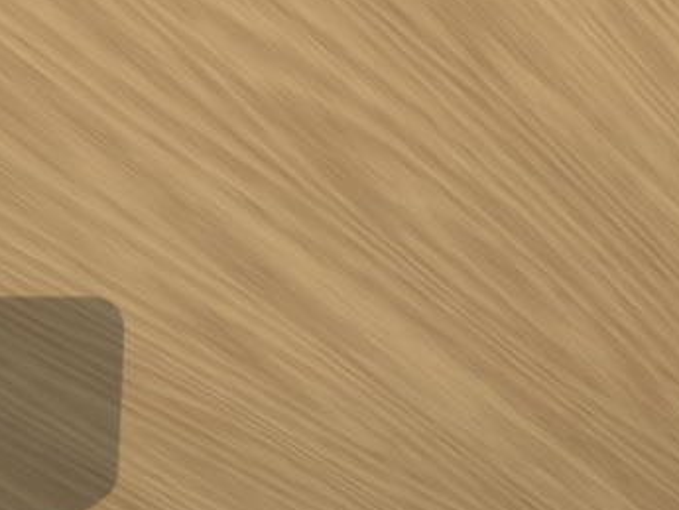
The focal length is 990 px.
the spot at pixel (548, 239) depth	8 inches
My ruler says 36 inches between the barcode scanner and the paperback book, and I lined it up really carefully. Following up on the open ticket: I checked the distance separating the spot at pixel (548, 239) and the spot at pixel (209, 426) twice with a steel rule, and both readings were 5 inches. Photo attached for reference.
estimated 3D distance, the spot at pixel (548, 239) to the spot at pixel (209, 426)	5 inches
